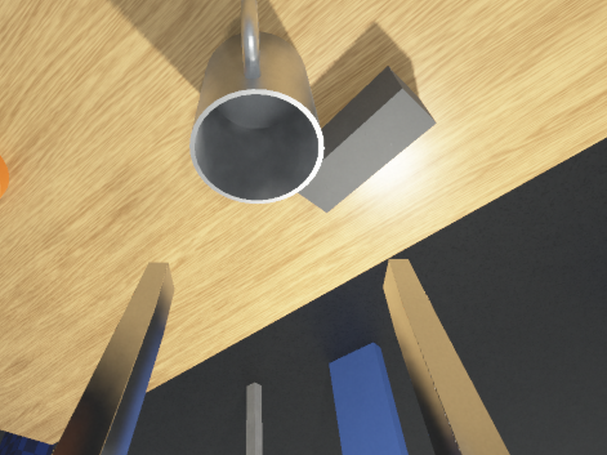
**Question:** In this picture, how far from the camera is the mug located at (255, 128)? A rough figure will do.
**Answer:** 0.36 m.

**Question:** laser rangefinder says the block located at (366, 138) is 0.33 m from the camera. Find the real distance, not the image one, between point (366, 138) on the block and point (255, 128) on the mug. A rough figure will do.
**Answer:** 0.1 m.

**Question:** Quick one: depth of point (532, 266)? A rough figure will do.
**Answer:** 1.77 m.

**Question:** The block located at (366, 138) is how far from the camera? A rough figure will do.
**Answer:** 0.33 m.

